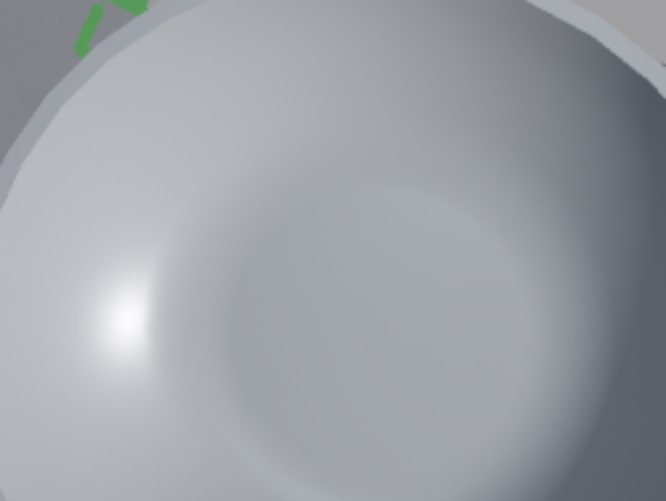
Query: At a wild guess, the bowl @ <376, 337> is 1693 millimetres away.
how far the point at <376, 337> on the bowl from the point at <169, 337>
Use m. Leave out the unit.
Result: 0.04
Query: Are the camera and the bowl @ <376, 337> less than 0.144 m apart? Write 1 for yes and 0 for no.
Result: 0
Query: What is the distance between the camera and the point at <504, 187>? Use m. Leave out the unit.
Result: 0.2
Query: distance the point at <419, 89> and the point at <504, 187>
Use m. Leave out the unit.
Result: 0.025
